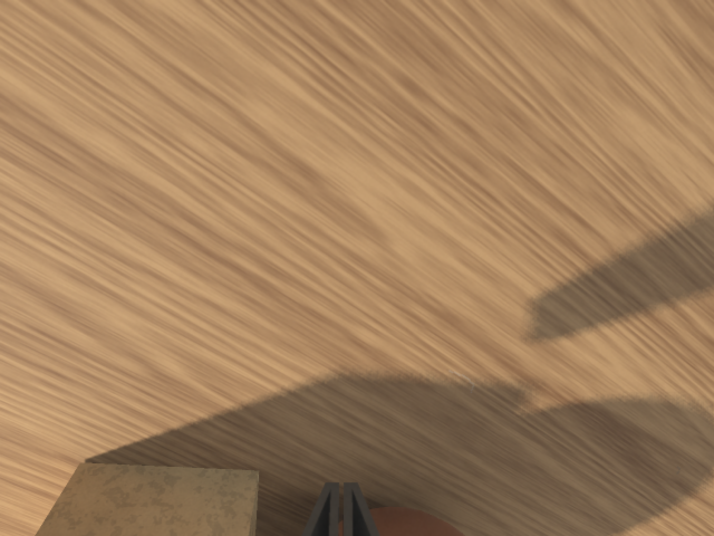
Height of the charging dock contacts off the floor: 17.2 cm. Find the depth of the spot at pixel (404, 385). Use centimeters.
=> 13.4
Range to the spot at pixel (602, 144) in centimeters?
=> 10.9
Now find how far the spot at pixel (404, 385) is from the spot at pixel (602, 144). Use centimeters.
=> 8.1
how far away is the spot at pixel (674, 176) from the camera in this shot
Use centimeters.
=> 11.4
